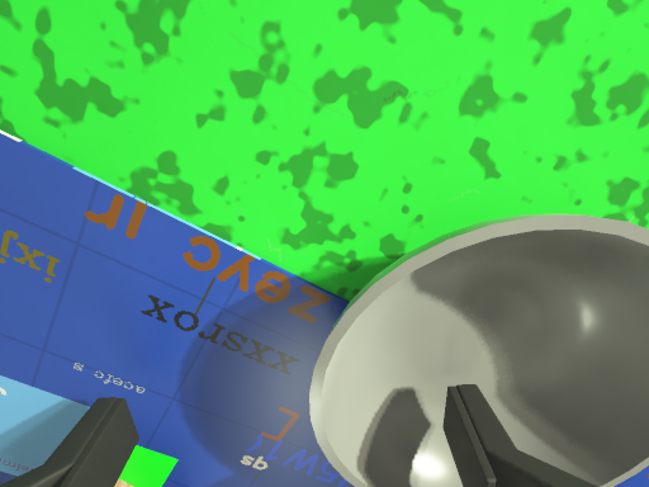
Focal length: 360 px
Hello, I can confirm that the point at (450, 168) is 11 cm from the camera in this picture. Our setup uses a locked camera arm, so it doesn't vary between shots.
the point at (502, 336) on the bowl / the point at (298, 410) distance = 9 cm
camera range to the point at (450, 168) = 11 cm
